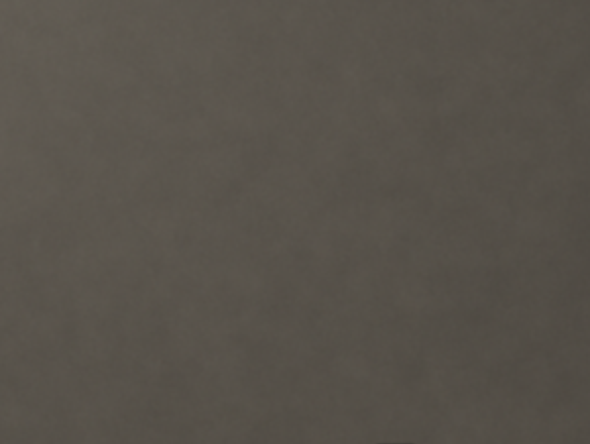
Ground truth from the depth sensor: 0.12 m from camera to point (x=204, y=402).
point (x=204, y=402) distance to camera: 0.12 m.
